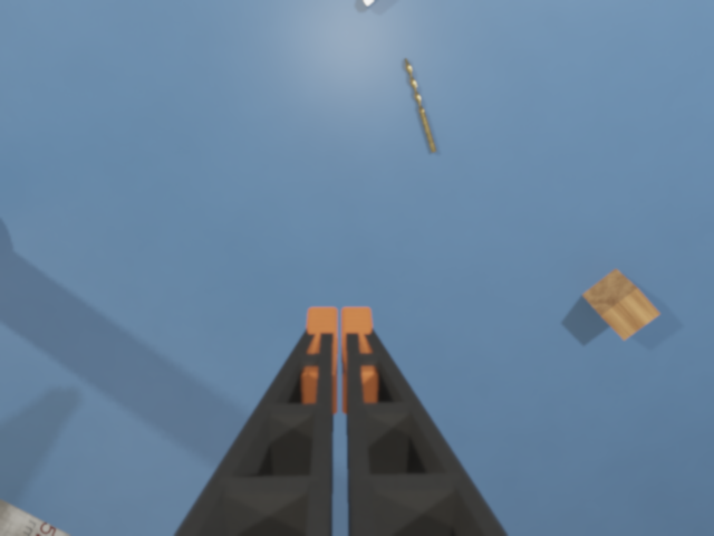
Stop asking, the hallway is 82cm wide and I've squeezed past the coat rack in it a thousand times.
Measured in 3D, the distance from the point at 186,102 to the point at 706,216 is 37cm.
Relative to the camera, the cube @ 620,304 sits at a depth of 38cm.
